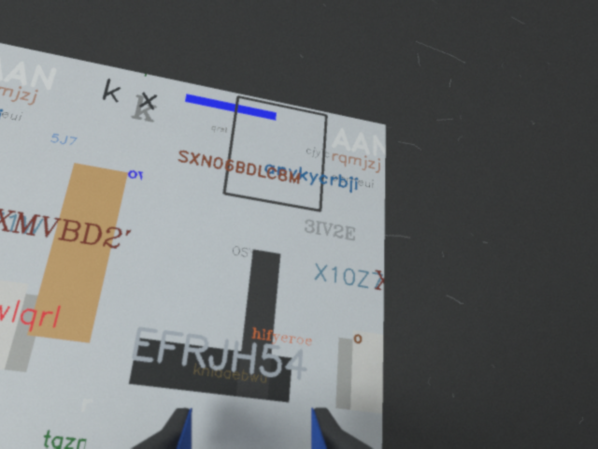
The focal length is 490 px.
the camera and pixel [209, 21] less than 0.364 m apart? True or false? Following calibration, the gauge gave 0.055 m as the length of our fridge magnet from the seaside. true
